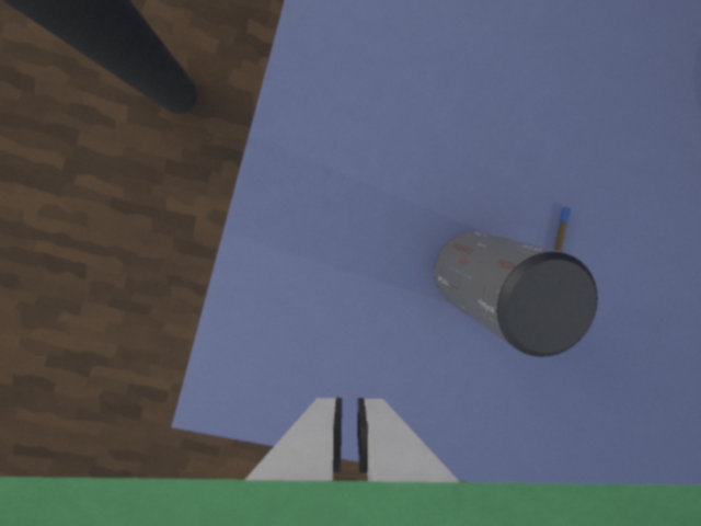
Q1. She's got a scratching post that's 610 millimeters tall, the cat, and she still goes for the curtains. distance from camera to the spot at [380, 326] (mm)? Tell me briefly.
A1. About 406 millimeters.

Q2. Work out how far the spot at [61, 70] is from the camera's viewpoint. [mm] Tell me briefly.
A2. About 1060 millimeters.

